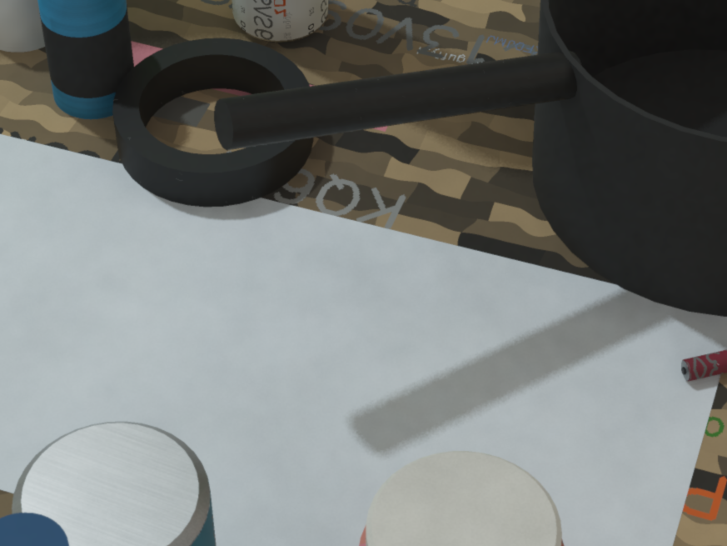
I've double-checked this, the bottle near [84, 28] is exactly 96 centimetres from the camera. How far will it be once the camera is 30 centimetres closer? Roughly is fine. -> It works out to 66 centimetres.
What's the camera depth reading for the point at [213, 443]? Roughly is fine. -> The camera is 86 centimetres from the point at [213, 443].
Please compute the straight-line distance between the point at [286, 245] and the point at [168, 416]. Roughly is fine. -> It comes to 12 centimetres.
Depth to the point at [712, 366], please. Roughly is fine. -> 88 centimetres.
